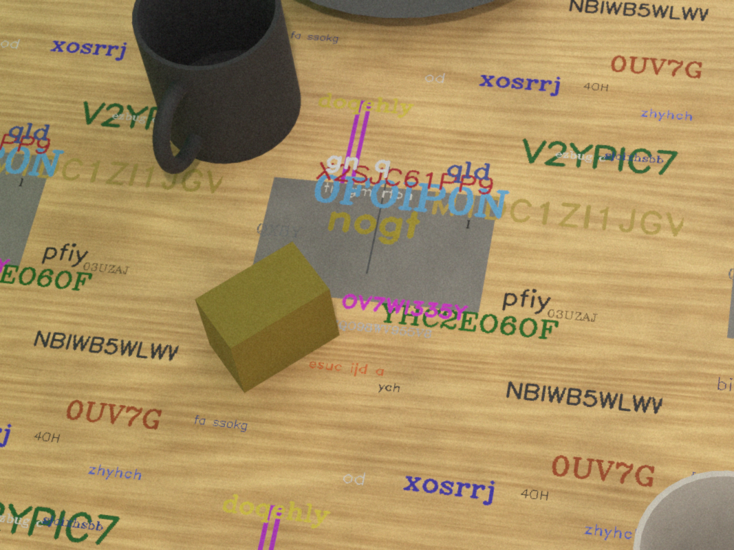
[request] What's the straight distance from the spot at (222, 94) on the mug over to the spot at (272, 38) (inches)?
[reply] ~1.7 inches
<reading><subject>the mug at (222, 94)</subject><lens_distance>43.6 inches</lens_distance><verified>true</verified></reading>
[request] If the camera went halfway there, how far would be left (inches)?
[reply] 21.8 inches
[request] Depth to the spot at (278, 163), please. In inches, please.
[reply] ~45.6 inches
